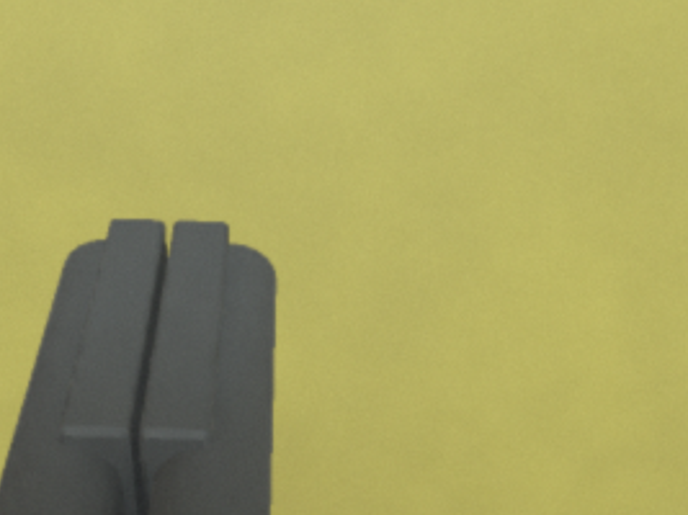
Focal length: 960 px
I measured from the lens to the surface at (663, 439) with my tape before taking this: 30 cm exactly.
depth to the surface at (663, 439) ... 30 cm
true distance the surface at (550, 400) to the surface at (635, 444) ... 3.2 cm
